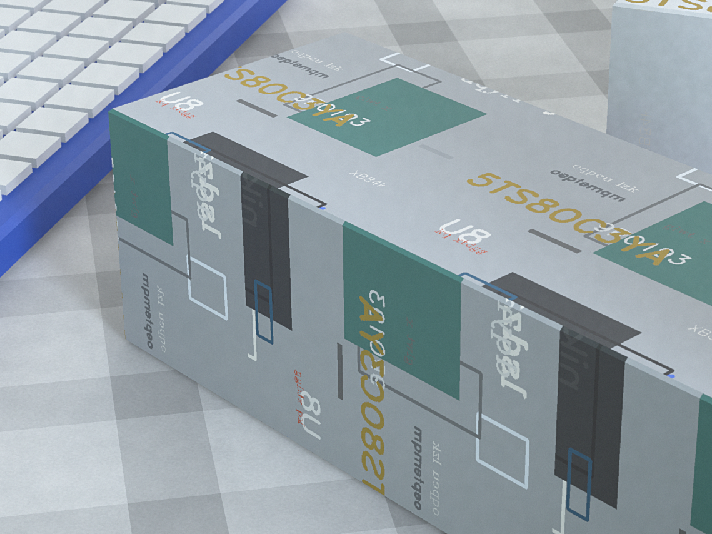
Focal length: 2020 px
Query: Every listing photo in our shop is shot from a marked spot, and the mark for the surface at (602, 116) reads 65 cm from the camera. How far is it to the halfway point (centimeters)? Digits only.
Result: 32.5
